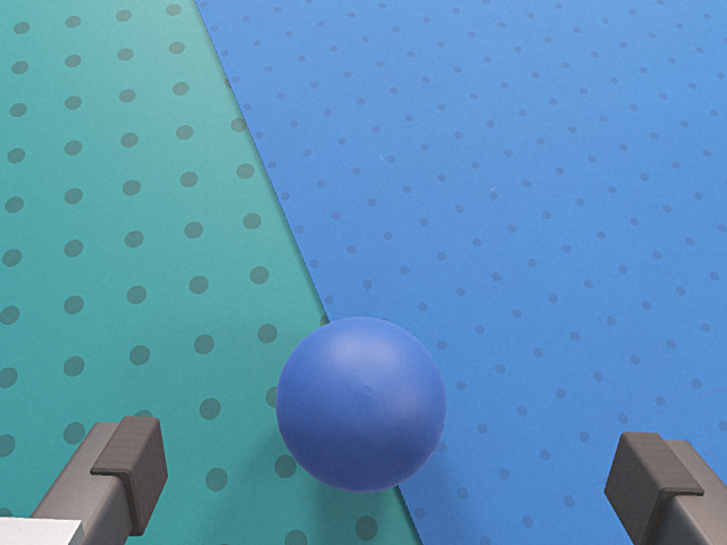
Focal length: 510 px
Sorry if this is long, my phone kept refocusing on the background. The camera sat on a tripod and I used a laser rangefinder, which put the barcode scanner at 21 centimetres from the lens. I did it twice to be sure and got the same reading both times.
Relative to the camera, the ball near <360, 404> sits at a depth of 14.3 centimetres.
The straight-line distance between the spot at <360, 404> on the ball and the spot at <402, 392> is 1.3 centimetres.
